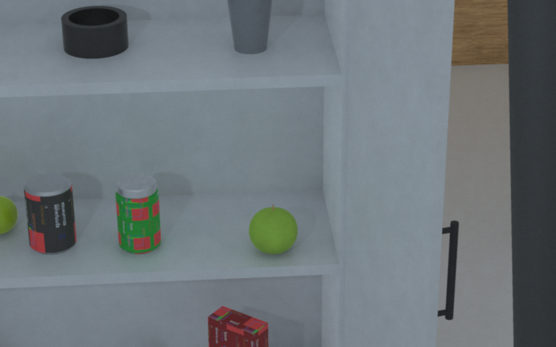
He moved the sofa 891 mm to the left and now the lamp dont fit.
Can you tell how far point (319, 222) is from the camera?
2226 mm.
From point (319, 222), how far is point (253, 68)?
350 mm.
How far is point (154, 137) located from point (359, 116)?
455 mm.
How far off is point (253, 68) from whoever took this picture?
1987 mm.
